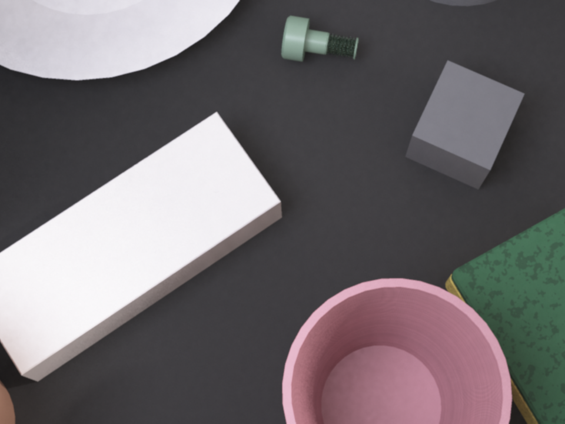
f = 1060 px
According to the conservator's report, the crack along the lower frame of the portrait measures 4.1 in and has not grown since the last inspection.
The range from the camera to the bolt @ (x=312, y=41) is 18.1 in.
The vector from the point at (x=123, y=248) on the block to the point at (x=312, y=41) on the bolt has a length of 4.8 in.
